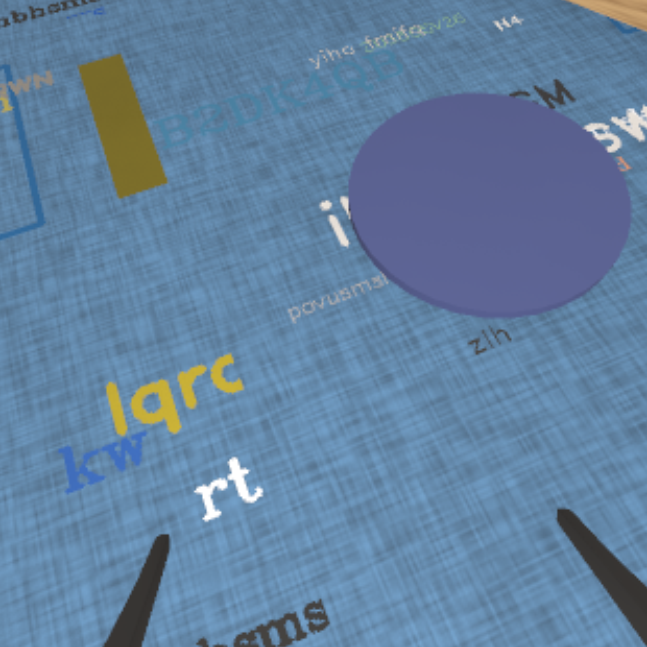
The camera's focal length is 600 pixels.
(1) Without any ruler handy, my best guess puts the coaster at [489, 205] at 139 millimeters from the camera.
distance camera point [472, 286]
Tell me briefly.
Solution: The camera is separated from point [472, 286] by 181 millimeters.
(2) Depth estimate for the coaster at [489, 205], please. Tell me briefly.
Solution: The z-distance from the camera to the coaster at [489, 205] is 195 millimeters.
